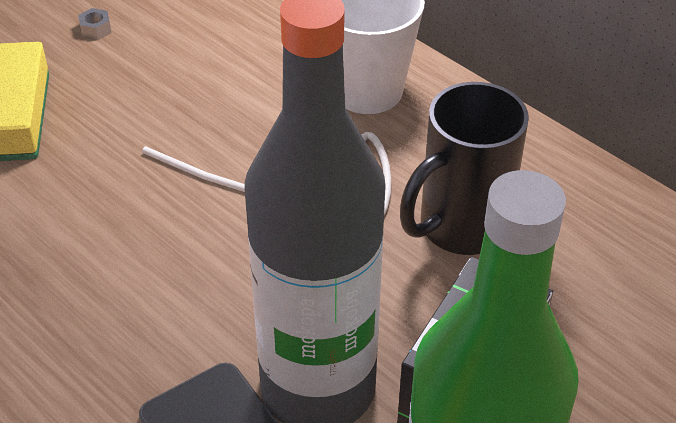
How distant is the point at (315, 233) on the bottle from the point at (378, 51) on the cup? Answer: 318 millimeters
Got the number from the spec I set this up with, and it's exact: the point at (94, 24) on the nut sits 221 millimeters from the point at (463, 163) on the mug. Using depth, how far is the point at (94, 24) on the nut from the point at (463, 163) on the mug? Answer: 221 millimeters
